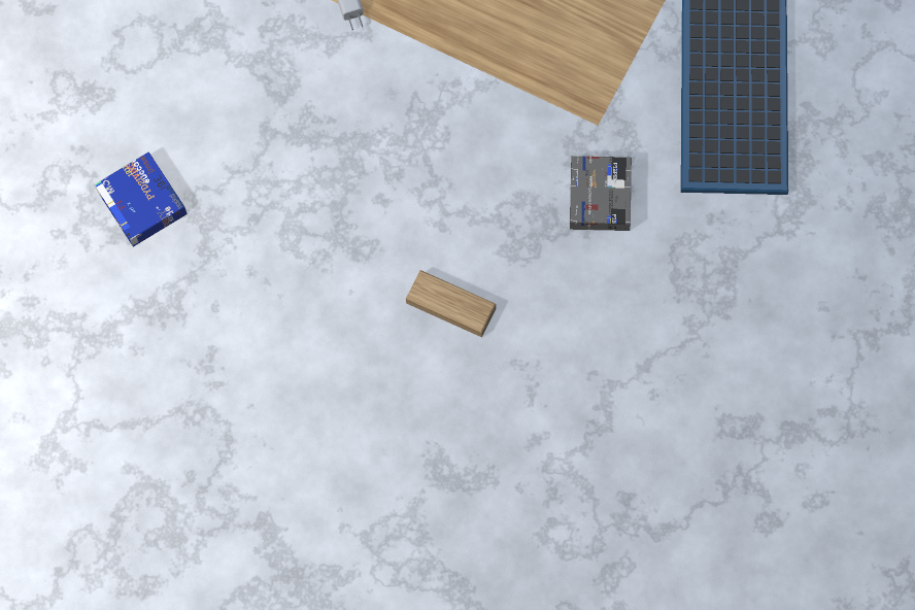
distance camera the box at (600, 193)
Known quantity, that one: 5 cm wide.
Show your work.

Actual size ≈ 5.0 cm, as given
Edge pixels: (571, 192), (630, 194)
Size in the image = √((630 − 571)² + (194 − 192)²) = 59 px
Focal length ≈ 2790 px
Distance from the camera = focal length × actual size / size in the image = 2790 × 5.0 / 59 = 236.4 cm
